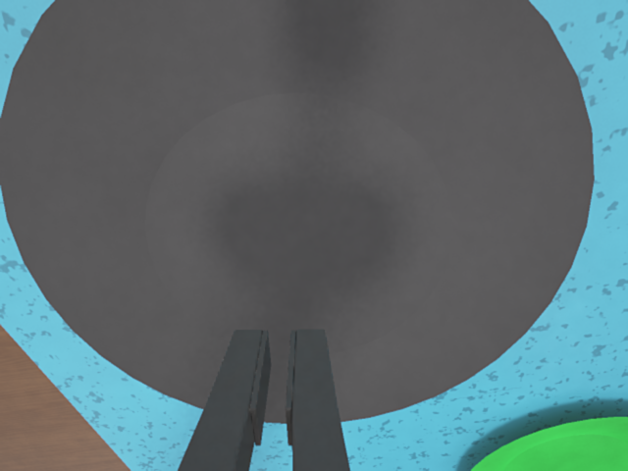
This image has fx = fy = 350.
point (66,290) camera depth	17.9 cm
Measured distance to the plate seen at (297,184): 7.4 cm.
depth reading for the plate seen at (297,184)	7.4 cm
